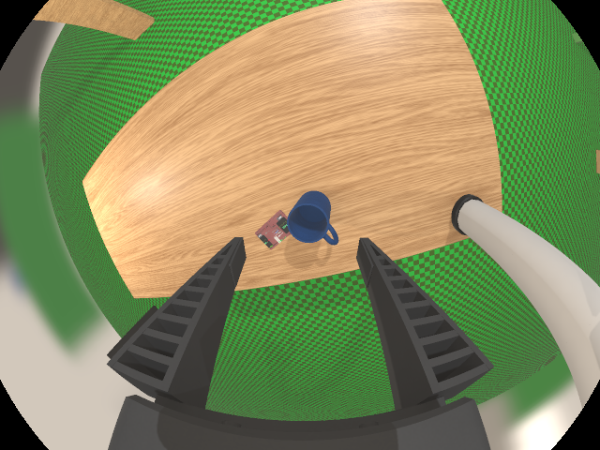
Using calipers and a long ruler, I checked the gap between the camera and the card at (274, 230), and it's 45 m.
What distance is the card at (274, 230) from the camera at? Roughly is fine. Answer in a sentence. 45 m can't be right. It looks like about 45 cm.
